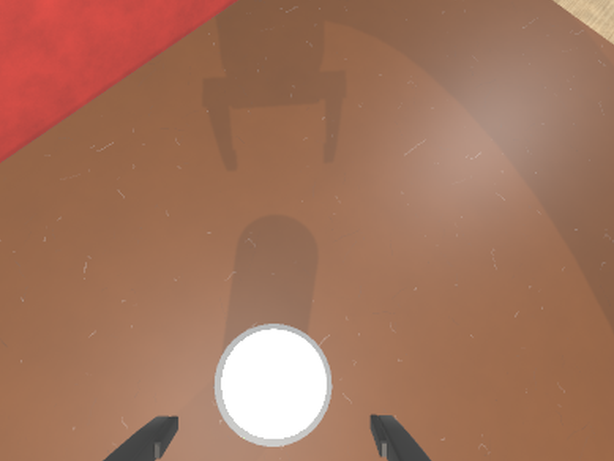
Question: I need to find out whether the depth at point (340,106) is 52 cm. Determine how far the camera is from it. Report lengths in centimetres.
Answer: ~47.5 cm

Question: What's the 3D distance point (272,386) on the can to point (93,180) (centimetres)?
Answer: ~26.6 cm

